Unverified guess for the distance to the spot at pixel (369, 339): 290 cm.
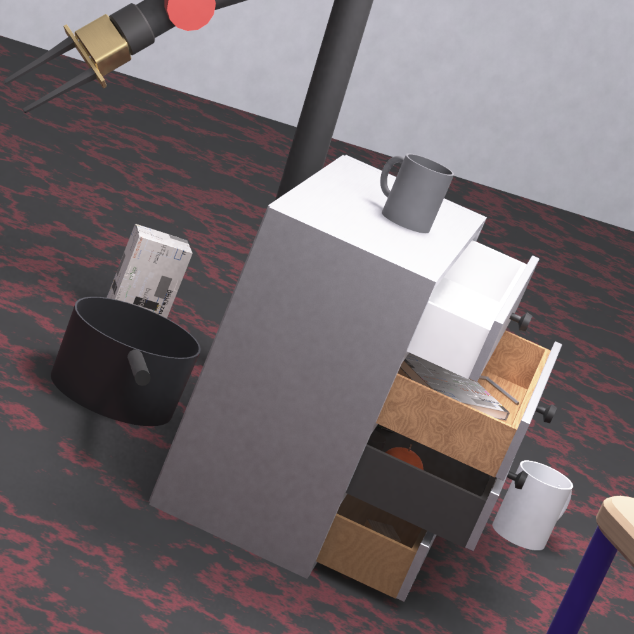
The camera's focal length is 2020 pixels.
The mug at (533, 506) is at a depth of 310 cm.
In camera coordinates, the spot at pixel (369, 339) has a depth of 260 cm.
